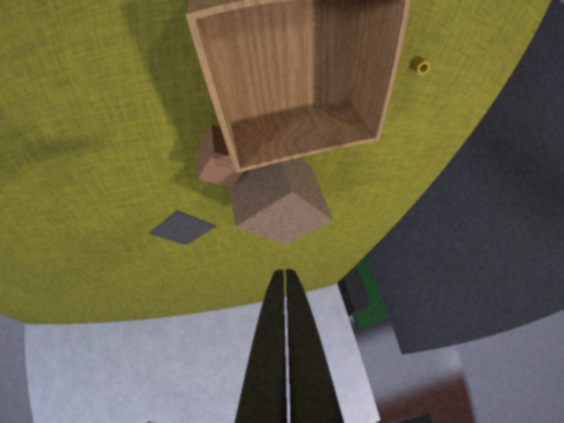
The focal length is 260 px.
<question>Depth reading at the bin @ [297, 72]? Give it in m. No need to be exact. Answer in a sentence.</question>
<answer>The camera sees the bin @ [297, 72] at a depth of 0.19 meters.</answer>
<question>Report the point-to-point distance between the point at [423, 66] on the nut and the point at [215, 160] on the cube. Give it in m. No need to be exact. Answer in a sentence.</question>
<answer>The point at [423, 66] on the nut and the point at [215, 160] on the cube are 0.22 meters apart.</answer>
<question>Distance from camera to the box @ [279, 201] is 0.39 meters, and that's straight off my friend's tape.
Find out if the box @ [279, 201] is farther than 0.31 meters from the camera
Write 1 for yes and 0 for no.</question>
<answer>1</answer>
